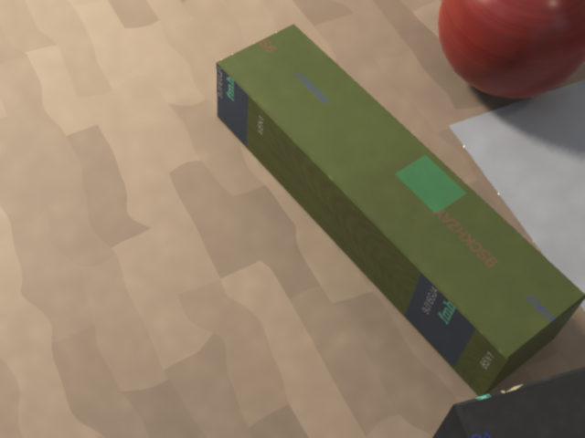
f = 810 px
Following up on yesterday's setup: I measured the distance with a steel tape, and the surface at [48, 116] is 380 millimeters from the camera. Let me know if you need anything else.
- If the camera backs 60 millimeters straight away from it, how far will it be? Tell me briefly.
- That would be 440 millimeters.
